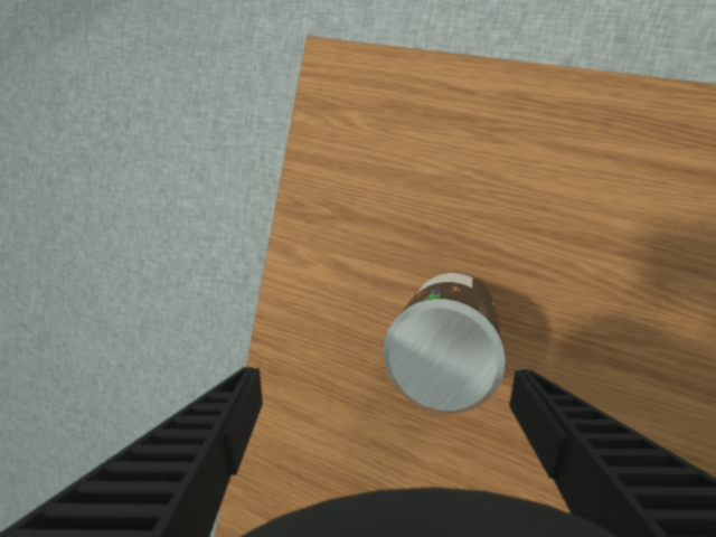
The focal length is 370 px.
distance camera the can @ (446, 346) 19.8 centimeters.
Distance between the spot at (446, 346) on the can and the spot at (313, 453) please 25 centimeters.
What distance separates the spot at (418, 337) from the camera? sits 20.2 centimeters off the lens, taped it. 20.2 centimeters.
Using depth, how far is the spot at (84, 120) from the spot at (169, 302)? 78.8 centimeters.
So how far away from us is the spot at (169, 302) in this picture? 141 centimeters.
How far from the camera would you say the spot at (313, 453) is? 37.6 centimeters.
